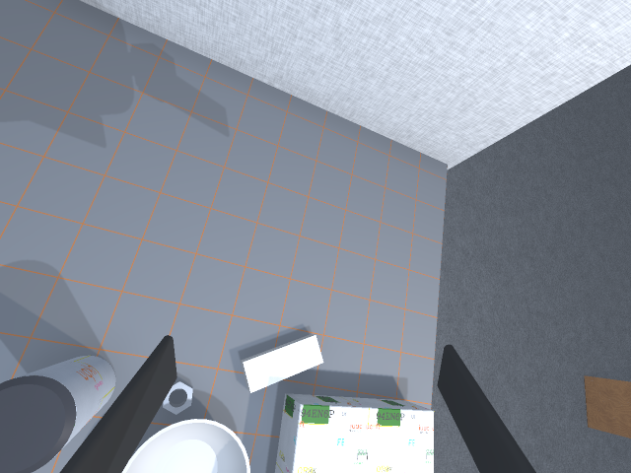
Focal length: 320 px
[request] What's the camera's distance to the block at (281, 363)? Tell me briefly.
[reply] Roughly 13.9 inches from the viewpoint.
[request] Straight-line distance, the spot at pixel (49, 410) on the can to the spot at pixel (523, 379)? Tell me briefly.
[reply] 74.5 inches
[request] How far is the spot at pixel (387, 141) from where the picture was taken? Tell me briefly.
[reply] Approximately 20.1 inches.
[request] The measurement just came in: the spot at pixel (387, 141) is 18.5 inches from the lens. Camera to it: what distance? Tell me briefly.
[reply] The answer is 18.5 inches.
